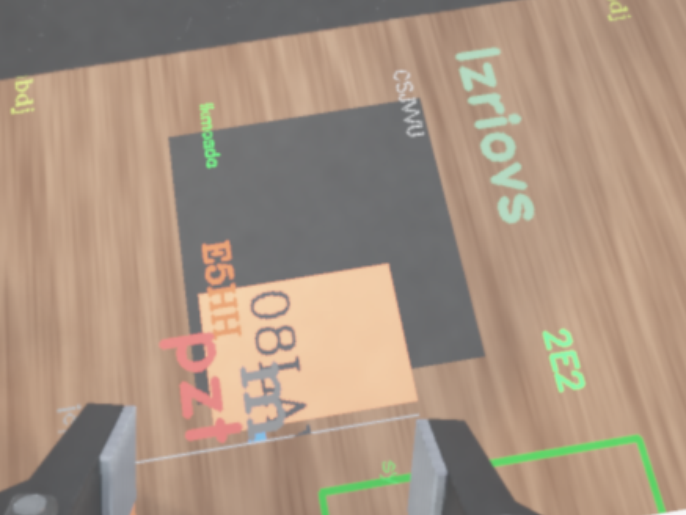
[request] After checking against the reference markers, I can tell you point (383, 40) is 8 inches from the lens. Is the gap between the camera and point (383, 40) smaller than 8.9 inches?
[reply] Yep.
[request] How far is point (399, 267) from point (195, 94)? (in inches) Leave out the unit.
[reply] 3.2
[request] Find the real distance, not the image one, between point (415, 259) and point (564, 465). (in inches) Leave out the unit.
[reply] 2.5
